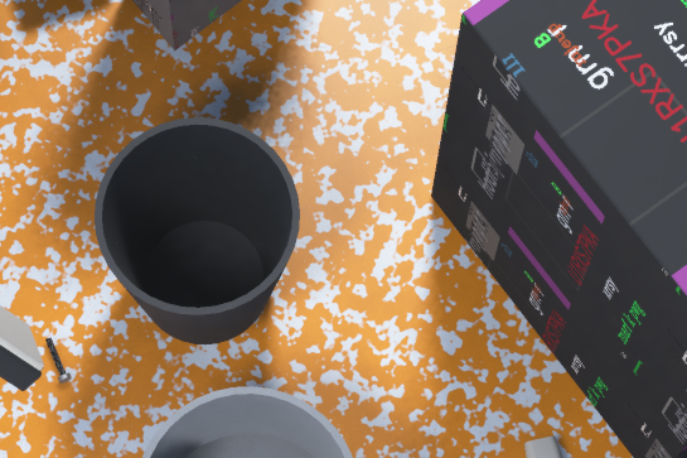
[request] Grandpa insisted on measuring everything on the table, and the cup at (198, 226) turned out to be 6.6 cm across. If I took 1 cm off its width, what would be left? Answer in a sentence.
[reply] That would be 5.6 cm.
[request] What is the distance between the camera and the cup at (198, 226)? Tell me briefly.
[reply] 96.1 cm from the camera.
